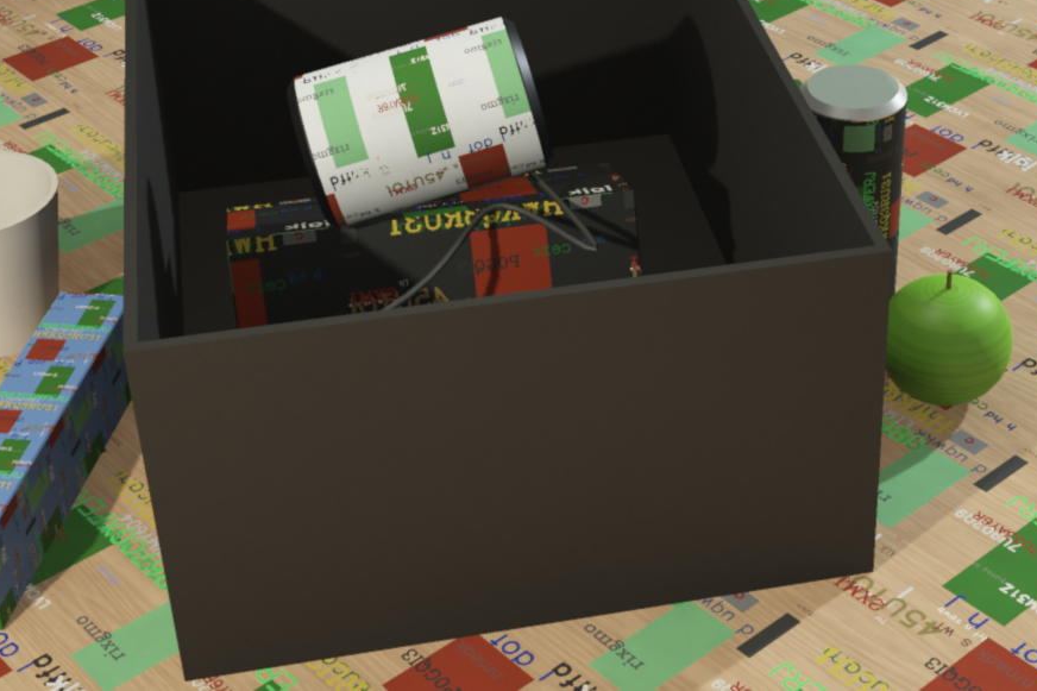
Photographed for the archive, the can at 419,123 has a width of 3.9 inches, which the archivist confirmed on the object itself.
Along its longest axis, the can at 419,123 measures 5.9 inches.
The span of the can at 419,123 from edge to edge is 3.9 inches.
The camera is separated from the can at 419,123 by 50.6 inches.
